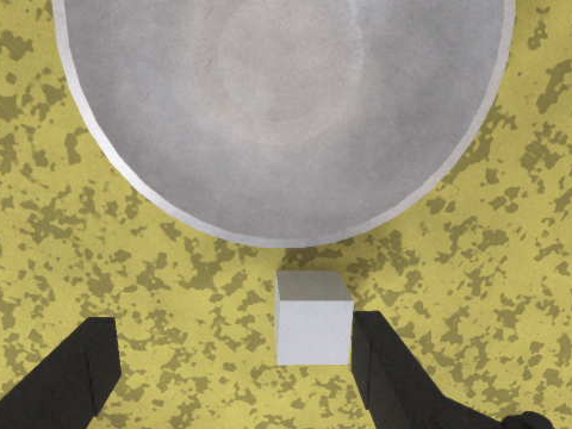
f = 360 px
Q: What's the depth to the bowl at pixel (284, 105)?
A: ~14.3 cm
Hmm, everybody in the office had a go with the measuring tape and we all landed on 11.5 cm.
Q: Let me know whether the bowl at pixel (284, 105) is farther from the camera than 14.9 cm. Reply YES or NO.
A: NO
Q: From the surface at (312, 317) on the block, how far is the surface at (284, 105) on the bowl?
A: ~6.7 cm
